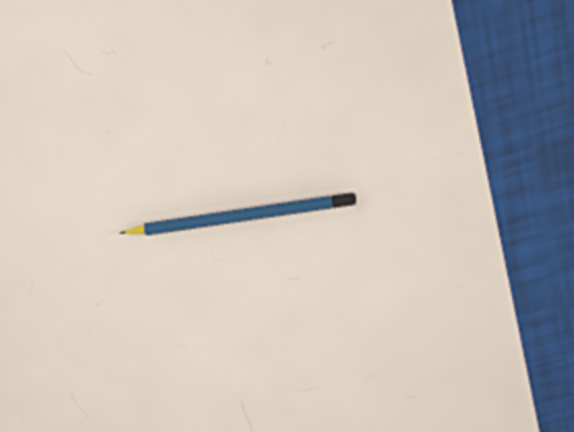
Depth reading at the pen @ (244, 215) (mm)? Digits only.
311

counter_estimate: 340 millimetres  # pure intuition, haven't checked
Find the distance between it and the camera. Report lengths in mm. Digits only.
311

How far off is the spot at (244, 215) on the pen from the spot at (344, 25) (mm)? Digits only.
109

